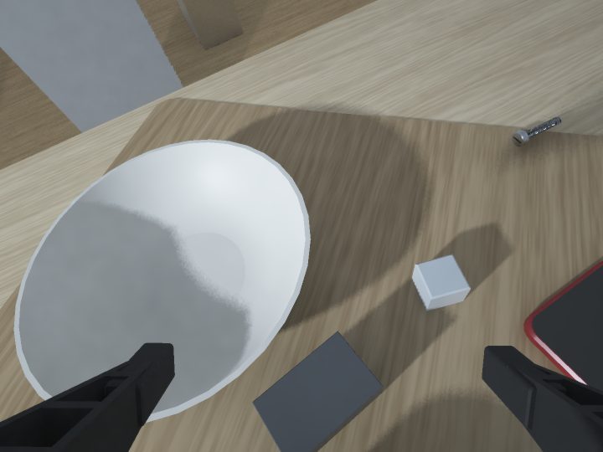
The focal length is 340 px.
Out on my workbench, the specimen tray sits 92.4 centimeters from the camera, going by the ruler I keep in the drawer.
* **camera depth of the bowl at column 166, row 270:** 25.2 centimeters
